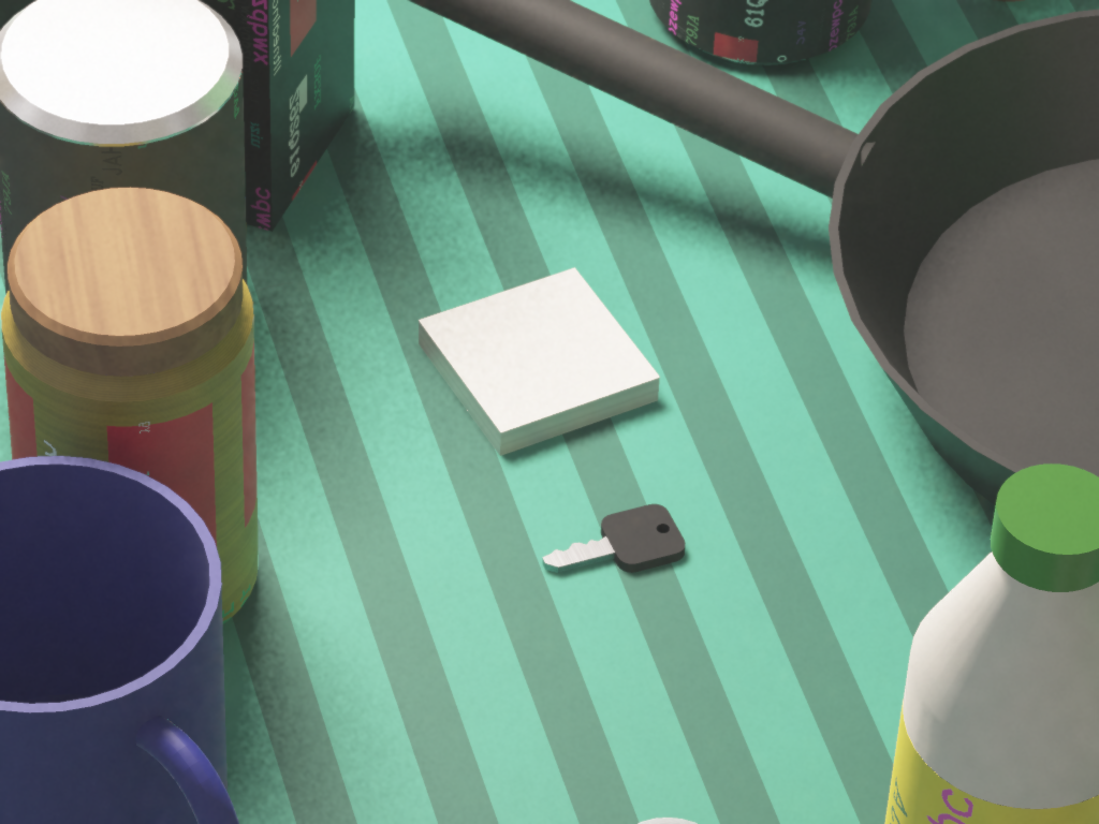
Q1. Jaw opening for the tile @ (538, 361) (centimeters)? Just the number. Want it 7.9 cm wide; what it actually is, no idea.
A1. 5.7

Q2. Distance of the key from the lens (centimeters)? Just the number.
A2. 120.7

